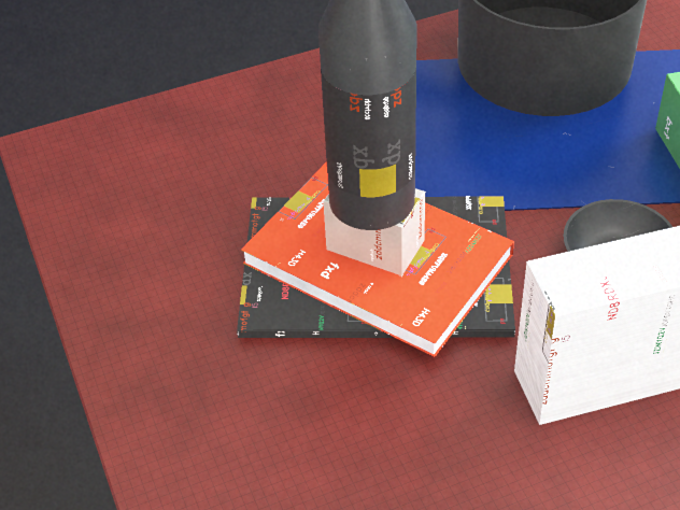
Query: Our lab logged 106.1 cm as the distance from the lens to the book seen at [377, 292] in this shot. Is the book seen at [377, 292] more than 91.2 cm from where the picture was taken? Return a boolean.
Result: True
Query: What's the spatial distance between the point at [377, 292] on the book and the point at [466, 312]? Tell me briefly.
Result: Straight line: 8.3 cm.
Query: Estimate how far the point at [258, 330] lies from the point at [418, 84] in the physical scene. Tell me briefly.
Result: 38.4 cm
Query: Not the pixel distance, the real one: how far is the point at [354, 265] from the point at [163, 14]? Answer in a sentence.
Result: It comes to 152 cm.
